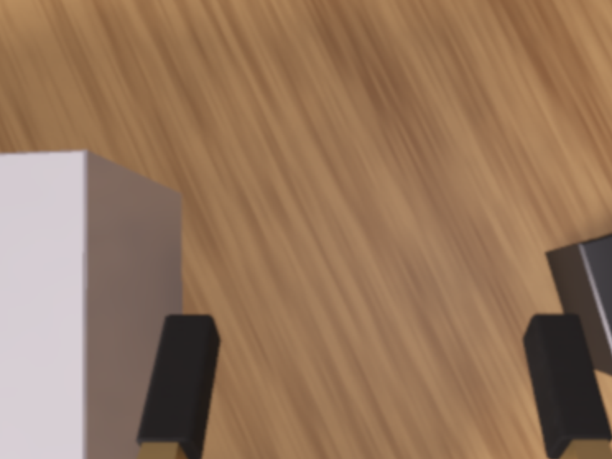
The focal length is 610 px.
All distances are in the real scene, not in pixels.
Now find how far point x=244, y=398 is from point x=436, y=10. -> Approx. 17.8 centimeters.
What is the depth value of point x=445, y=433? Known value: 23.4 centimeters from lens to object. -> 23.4 centimeters.
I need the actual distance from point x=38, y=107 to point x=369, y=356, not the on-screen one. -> Approx. 17.4 centimeters.
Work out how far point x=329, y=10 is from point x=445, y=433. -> Approx. 17.9 centimeters.
